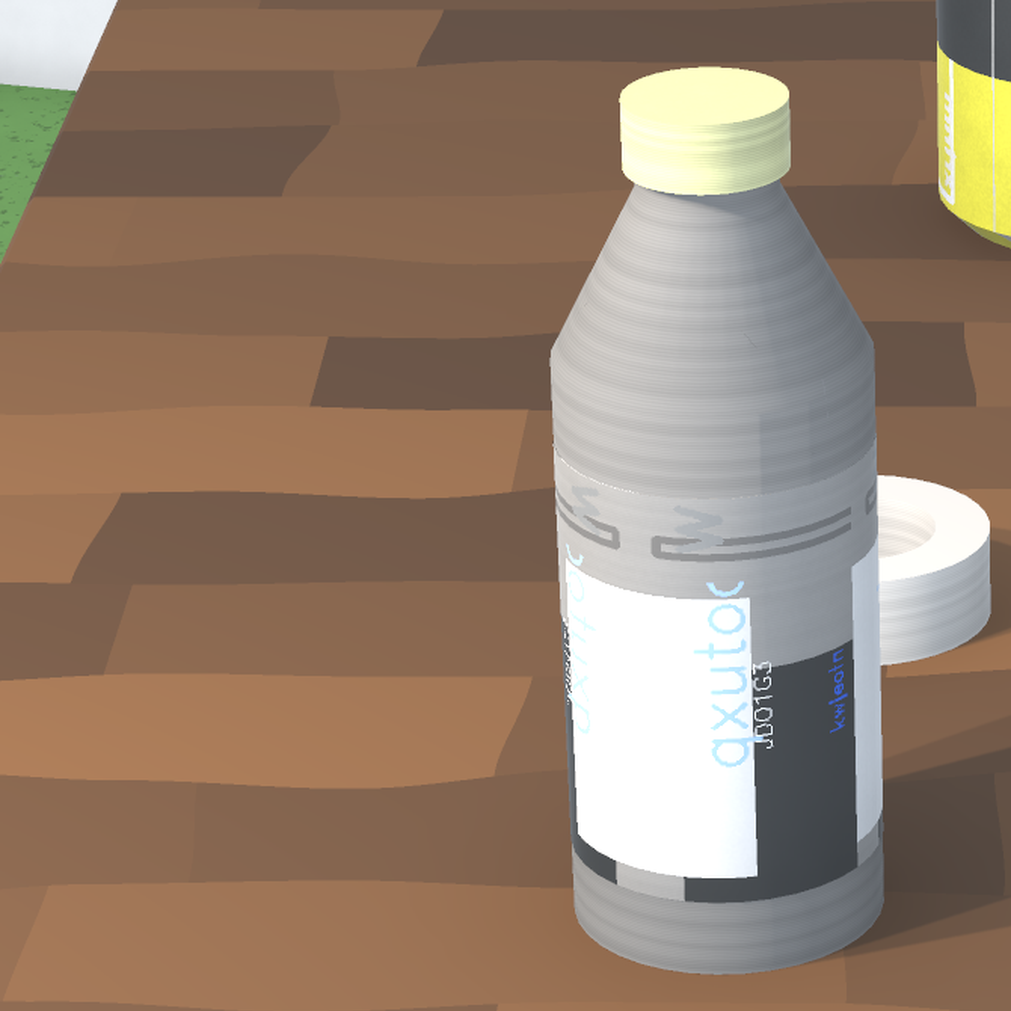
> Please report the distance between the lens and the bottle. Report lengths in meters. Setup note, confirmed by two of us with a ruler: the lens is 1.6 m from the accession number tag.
Approximately 0.98 m.
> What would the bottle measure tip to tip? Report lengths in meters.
Approximately 0.167 m.
